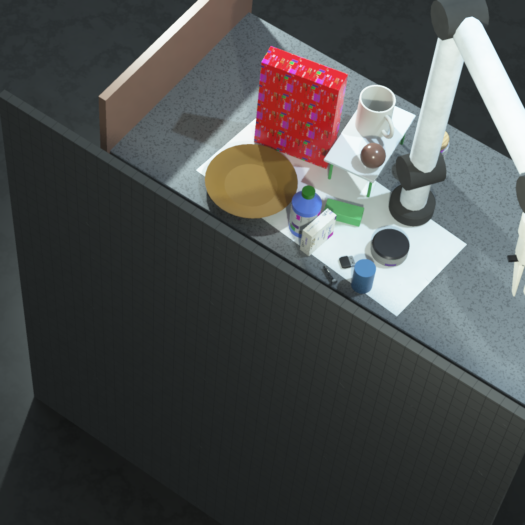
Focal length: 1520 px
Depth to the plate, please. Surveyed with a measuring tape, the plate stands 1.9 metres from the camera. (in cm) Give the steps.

Depth = 190.0 cm (your figure)
So the depth is 190.0 cm.
